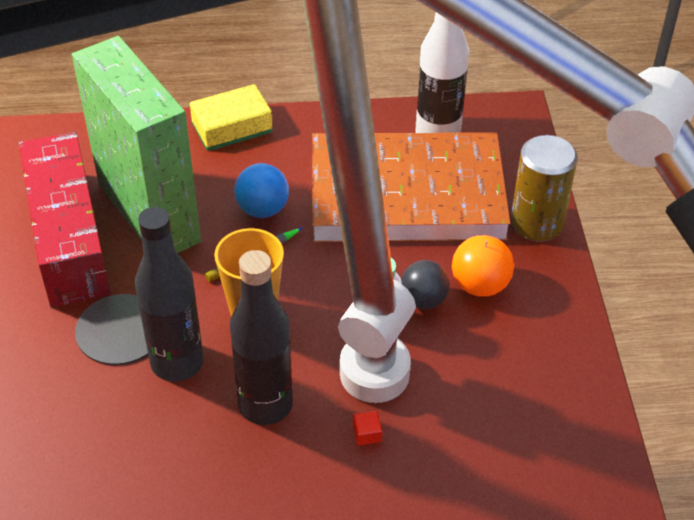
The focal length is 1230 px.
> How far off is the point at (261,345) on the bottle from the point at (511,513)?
30.9 centimetres
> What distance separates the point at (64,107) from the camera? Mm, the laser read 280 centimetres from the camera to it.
280 centimetres
